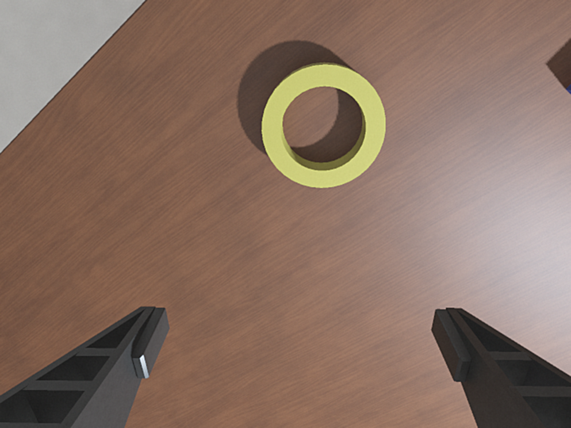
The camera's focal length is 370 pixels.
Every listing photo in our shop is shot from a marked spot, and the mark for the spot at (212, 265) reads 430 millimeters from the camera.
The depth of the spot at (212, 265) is 430 millimeters.
